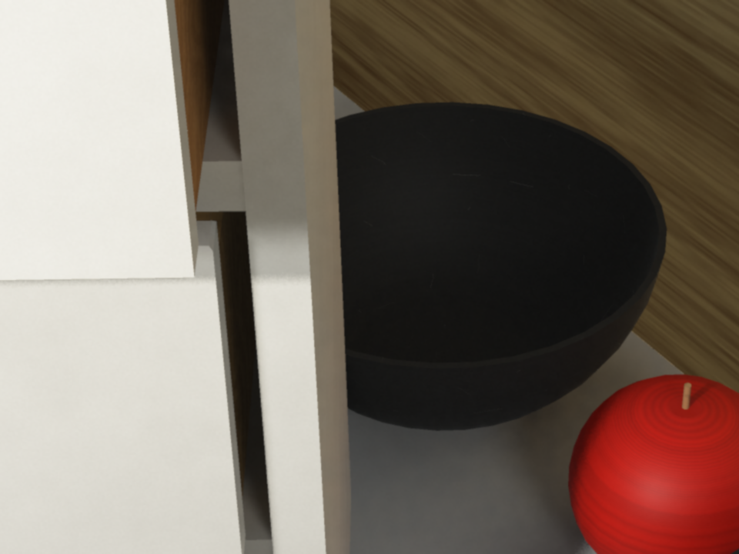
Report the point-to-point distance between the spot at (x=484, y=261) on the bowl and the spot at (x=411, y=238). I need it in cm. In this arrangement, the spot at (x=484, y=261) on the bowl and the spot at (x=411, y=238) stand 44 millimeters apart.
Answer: 4.4 cm
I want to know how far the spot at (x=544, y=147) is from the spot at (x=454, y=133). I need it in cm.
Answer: 5.3 cm
